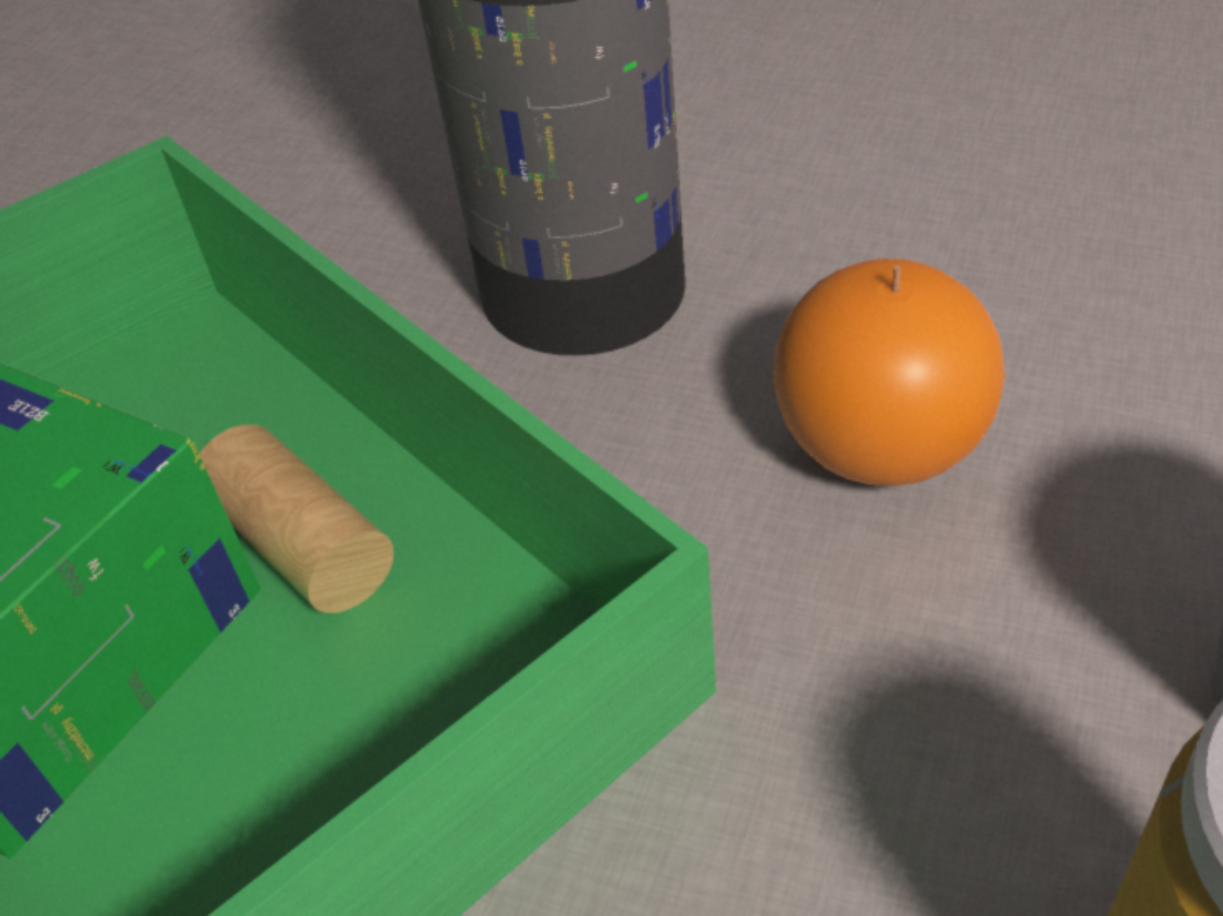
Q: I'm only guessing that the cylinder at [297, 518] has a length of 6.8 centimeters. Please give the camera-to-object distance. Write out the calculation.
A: True span ≈ 7.8 cm
Edge pixels: (208, 443), (373, 592)
Span in pixels = √((373 - 208)² + (592 - 443)²) = 222 px
Focal length ≈ 1340 px
Depth = focal length · true span / span in pixels = 1340 · 7.8 / 222 = 47.1 cm
